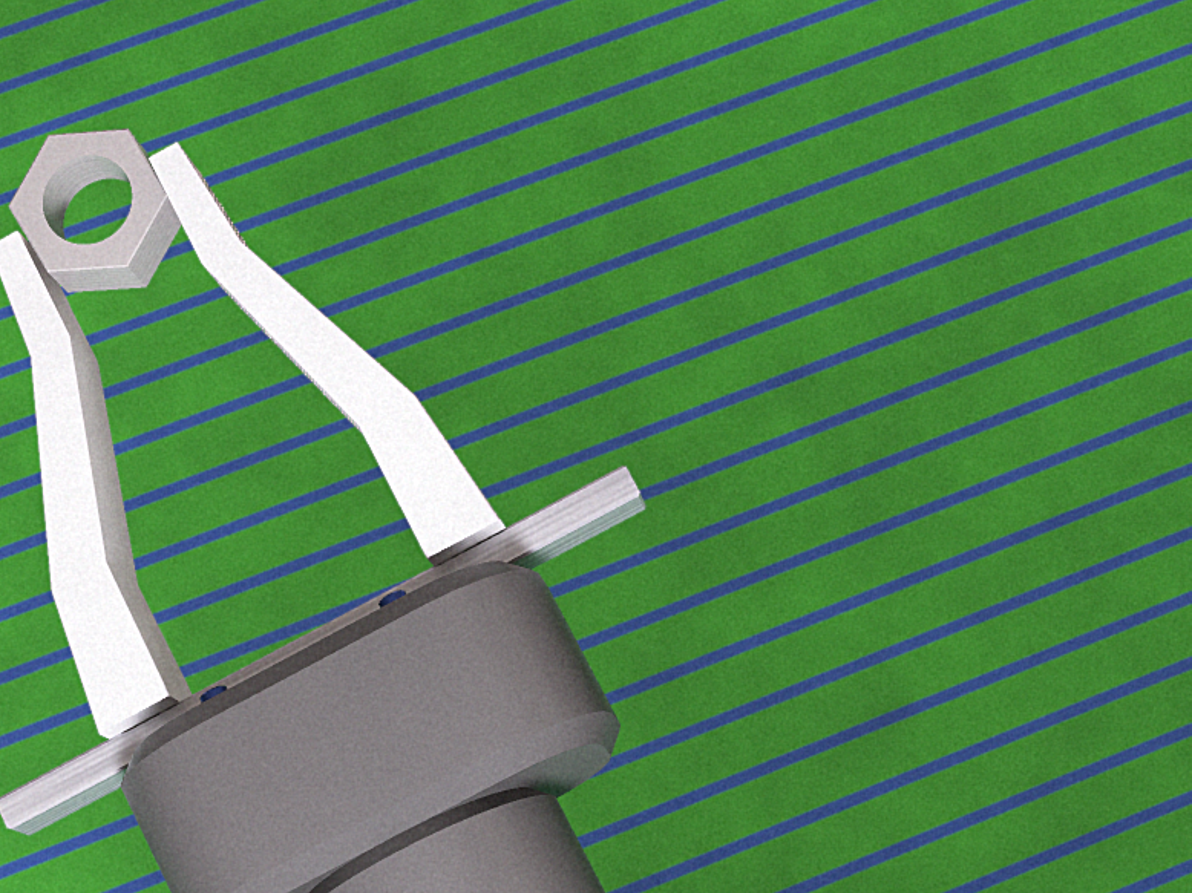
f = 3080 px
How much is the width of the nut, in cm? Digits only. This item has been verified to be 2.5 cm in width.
2.5

